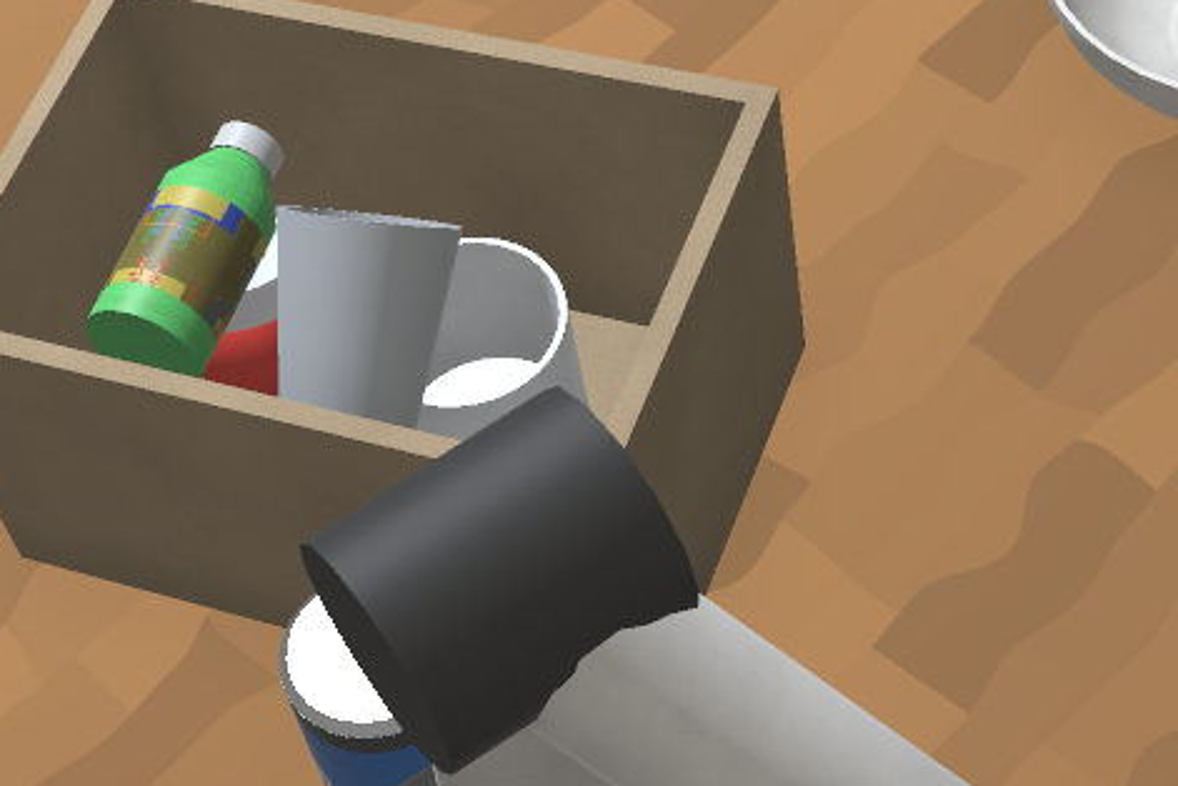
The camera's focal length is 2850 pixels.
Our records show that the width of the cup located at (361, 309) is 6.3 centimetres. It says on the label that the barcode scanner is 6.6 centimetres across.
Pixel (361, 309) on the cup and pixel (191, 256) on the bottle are 8.5 centimetres apart.
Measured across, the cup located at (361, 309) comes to 6.3 centimetres.
